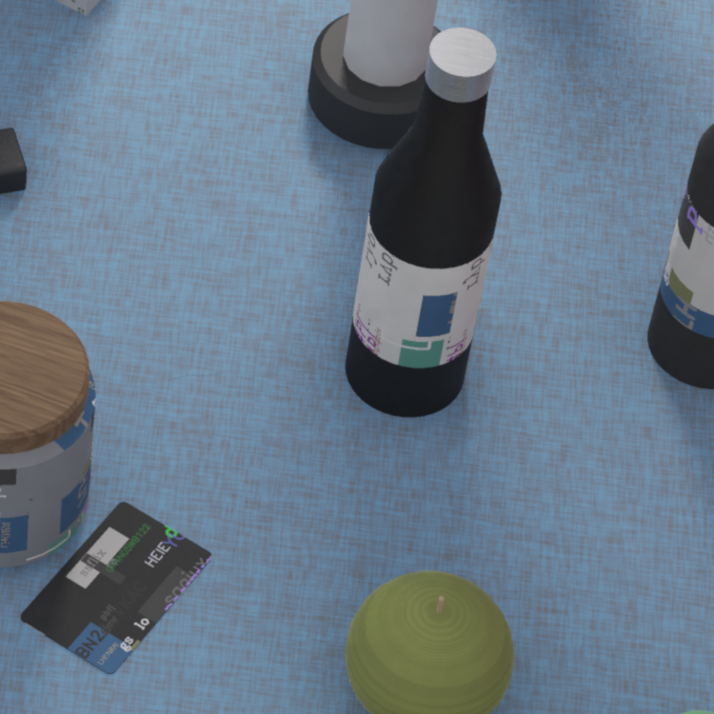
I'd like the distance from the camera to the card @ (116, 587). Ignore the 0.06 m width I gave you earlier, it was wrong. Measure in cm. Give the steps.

Real size ≈ 5.4 cm
Edge pixels: (75, 552), (157, 622)
Size in the image = sqrt((157 - 75)^2 + (622 - 552)^2) = 108 px
Focal length ≈ 3450 px
Depth = focal length * real size / size in the image = 3450 * 5.4 / 108 = 172.5 cm
